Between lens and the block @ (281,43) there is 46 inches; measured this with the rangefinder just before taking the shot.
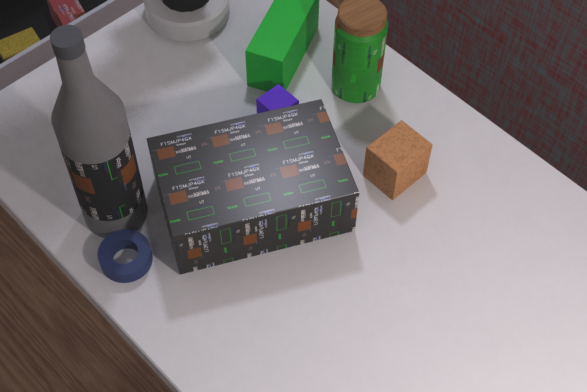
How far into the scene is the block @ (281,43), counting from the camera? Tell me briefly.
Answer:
46 inches from the camera.
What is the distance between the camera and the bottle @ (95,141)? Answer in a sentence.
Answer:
The depth is 36.5 inches.
